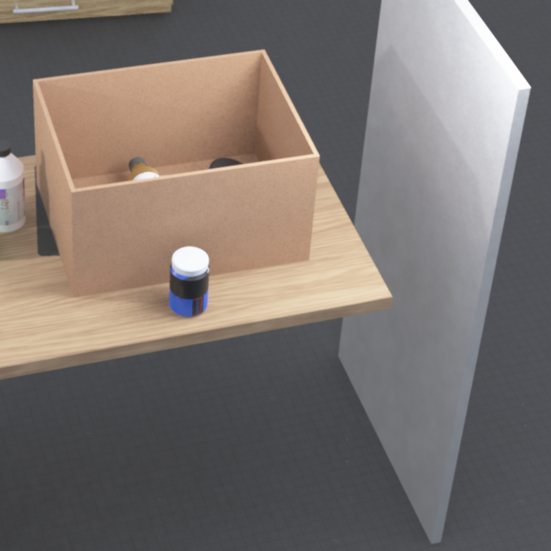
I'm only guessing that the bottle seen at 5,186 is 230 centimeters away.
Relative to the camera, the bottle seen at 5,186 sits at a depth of 286 centimeters.
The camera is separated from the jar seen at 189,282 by 273 centimeters.
